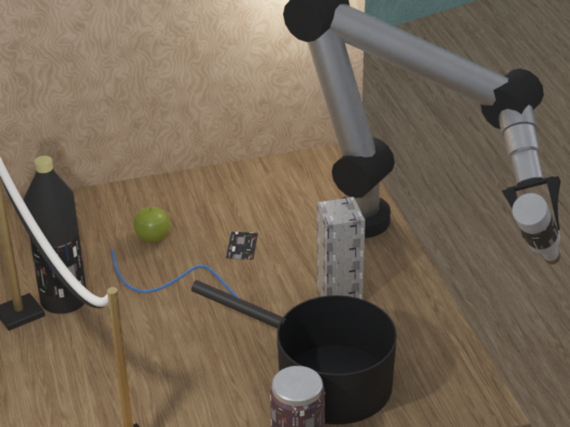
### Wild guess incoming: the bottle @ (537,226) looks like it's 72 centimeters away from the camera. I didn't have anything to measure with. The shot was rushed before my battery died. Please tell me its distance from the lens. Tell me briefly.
Around 223 centimeters.

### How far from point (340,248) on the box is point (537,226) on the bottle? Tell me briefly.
Close to 35 centimeters.

